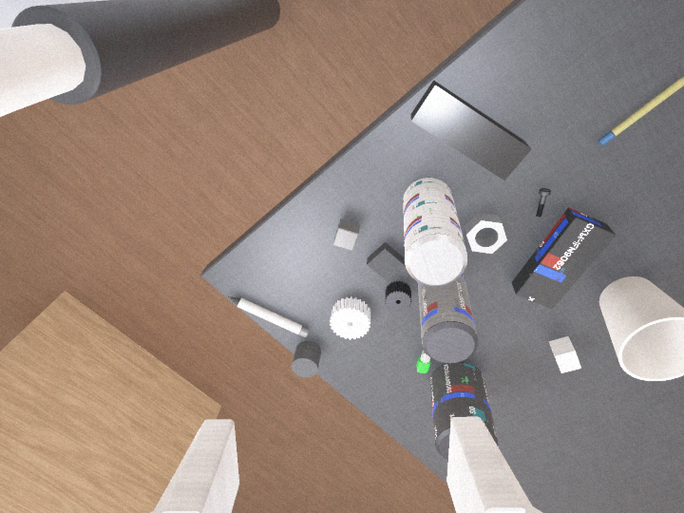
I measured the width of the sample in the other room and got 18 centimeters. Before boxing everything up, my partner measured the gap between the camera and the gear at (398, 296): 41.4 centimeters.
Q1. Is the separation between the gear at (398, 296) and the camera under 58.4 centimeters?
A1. Yep

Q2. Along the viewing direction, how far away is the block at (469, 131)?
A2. 32.8 centimeters

